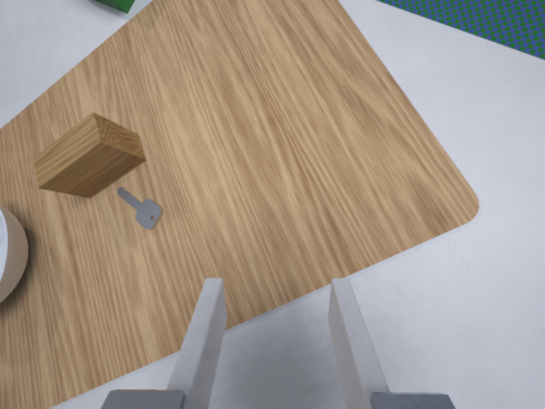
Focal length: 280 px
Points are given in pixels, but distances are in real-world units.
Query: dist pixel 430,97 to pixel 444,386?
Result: 6 inches
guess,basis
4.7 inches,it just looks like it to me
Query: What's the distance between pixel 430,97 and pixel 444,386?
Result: 6 inches
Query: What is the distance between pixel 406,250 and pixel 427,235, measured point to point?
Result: 0.5 inches
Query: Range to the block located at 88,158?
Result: 7.7 inches
